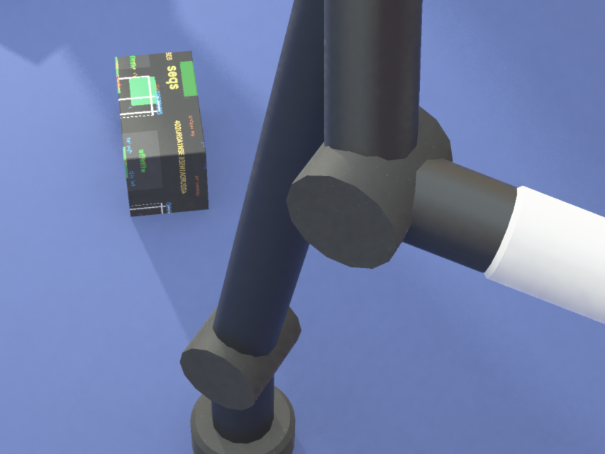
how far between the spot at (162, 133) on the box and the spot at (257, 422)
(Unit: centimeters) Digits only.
29.9
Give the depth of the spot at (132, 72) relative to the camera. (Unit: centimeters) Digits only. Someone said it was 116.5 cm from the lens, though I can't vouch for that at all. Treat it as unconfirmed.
120.7
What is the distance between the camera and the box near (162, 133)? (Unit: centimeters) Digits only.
115.6
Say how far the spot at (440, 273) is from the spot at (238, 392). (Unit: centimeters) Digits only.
29.6
